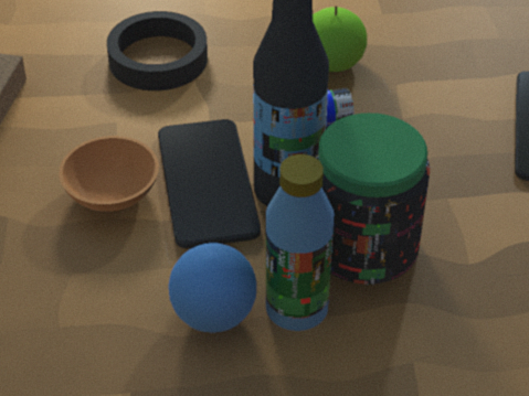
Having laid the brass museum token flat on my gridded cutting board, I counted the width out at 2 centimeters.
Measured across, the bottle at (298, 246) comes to 5 centimeters.
